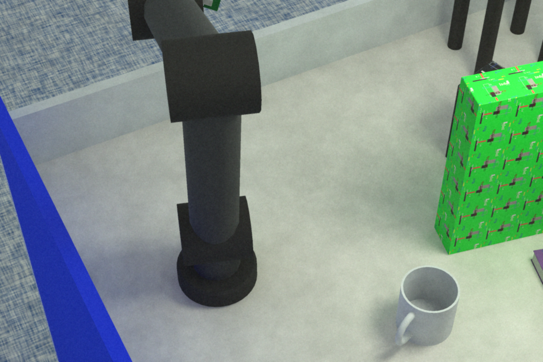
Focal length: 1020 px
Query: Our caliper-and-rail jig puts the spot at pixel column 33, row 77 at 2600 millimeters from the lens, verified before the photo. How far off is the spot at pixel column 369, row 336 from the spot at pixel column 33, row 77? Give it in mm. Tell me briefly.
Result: It comes to 1527 millimeters.
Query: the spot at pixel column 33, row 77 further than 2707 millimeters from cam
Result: no
